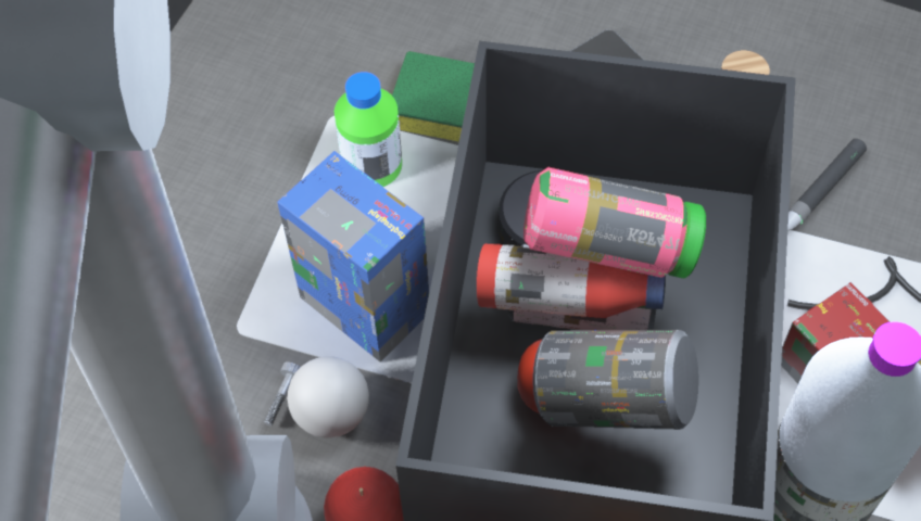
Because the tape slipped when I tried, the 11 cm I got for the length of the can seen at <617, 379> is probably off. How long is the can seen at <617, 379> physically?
12 cm.

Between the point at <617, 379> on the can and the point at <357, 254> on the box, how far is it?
22 cm.

